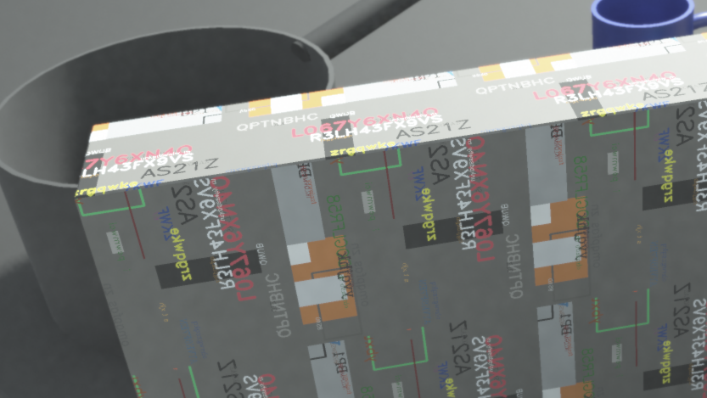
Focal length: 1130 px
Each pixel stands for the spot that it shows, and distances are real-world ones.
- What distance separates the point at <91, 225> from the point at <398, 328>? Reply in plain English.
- The Euclidean distance from the point at <91, 225> to the point at <398, 328> measures 0.134m.
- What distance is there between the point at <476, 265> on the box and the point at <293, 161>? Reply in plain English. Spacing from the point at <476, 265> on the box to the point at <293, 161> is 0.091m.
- Measured point to point, the point at <476, 265> on the box and the point at <293, 161> are 0.091m apart.
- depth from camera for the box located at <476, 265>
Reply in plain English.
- The box located at <476, 265> sits 0.471m from the camera.
